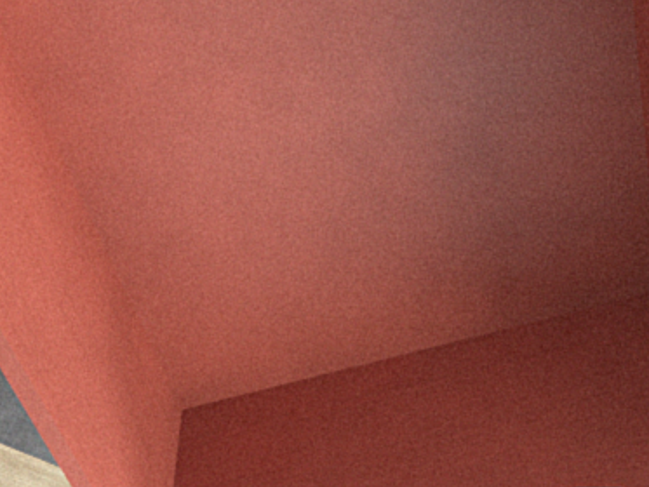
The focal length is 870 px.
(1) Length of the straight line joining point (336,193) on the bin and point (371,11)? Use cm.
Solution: 5.5cm
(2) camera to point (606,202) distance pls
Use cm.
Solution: 27.7cm
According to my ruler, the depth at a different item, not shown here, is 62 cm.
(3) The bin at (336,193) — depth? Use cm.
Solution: 27cm
